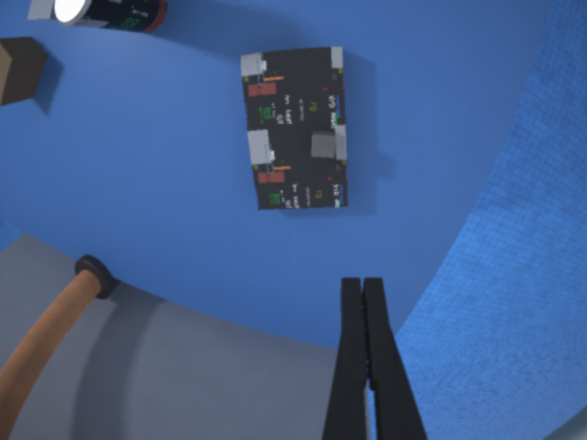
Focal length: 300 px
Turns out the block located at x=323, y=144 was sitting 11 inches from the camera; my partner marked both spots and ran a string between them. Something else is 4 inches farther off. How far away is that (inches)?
15 inches.
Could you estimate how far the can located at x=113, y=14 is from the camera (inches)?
About 7.7 inches.
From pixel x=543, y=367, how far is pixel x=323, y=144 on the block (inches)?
About 102.5 inches.
